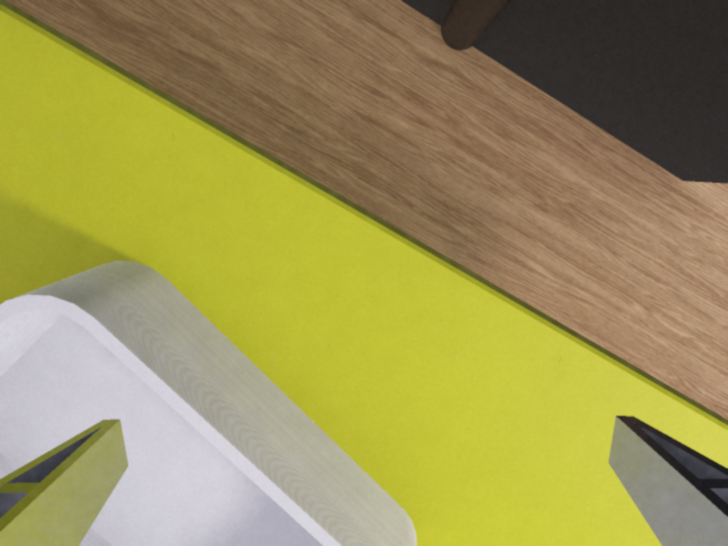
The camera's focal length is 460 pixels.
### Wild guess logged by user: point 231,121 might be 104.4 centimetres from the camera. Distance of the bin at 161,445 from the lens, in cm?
22.6 centimetres

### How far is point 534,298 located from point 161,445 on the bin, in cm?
108.2 centimetres

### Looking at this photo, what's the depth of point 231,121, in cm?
108.2 centimetres

